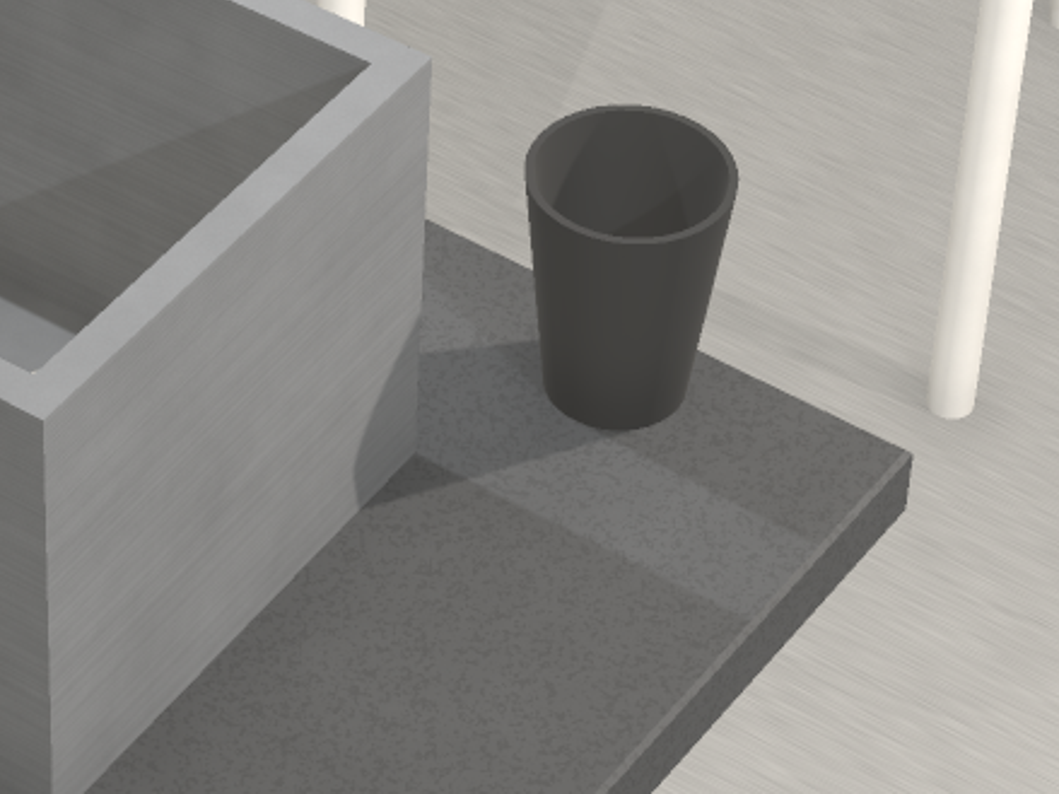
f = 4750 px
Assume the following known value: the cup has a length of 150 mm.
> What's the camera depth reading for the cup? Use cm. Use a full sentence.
Seen from the camera, the cup lies at a depth of 213 centimetres.
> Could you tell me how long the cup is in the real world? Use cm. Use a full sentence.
The overall length of the cup works out to 15 centimetres.
